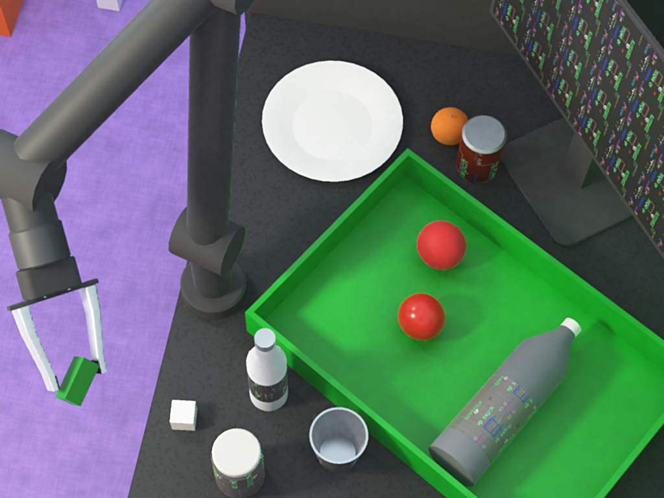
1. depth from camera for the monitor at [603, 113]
Looks like 2.08 m.
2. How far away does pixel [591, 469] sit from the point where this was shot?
Maybe 2.09 m.
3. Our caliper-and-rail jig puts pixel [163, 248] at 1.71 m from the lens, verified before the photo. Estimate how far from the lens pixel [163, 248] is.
That's 1.71 m.
